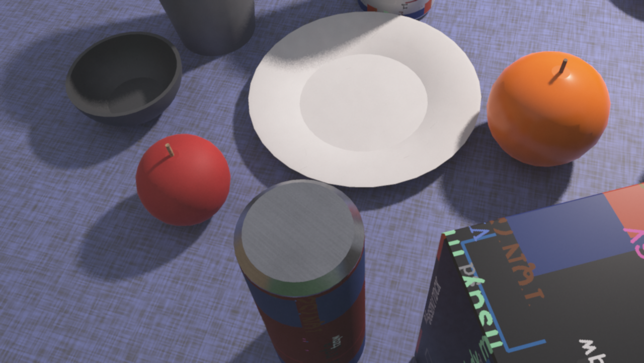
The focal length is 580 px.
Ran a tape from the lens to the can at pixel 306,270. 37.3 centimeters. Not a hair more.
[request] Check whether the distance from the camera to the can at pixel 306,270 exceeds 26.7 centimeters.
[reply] Yes.
